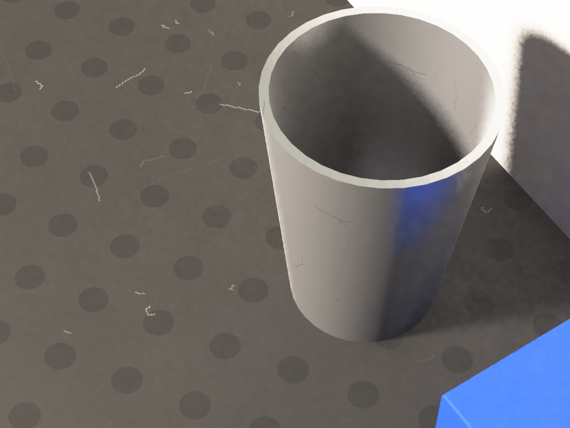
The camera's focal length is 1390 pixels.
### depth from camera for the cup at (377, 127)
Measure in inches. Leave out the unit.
18.5

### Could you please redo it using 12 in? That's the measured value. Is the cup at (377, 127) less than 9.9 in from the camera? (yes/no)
No.

